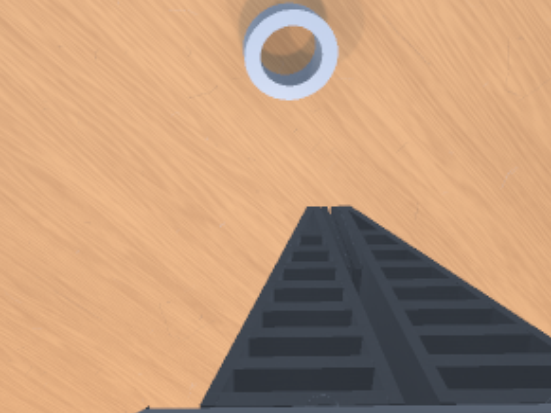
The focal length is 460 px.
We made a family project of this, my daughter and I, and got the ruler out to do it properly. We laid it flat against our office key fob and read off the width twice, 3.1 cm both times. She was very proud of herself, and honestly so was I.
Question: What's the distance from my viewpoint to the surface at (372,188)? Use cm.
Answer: 30 cm

